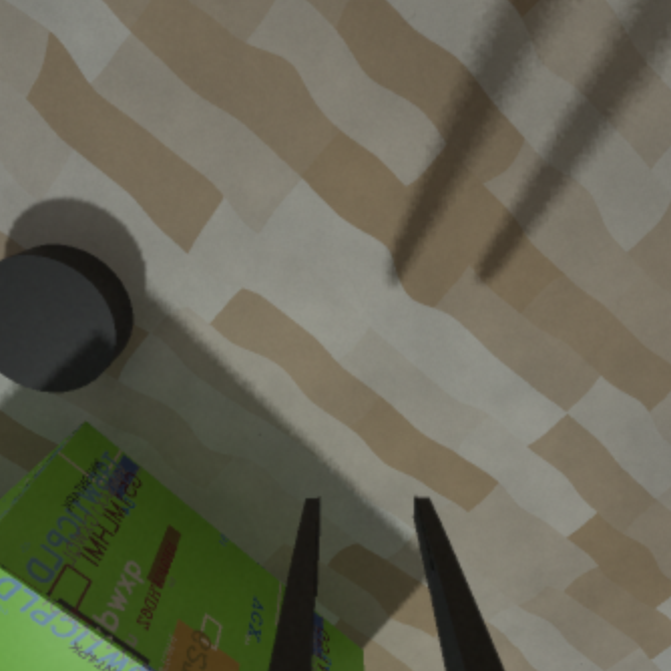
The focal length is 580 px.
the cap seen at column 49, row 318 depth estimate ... 21.1cm
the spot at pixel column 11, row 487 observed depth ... 25.9cm
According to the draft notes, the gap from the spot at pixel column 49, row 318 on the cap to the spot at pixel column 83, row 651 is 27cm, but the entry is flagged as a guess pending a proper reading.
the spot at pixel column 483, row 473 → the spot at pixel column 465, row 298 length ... 8.4cm
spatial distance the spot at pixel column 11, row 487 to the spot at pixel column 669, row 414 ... 29.7cm
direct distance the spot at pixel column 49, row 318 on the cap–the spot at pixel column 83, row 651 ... 11.5cm
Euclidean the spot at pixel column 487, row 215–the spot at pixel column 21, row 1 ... 17.4cm
